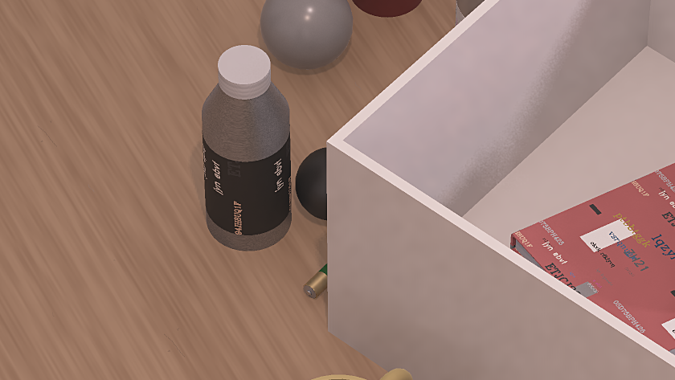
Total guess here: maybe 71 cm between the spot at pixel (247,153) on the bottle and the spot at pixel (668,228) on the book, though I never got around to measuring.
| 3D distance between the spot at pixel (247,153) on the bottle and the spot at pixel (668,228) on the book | 25 cm |
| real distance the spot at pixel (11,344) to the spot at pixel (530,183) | 33 cm |
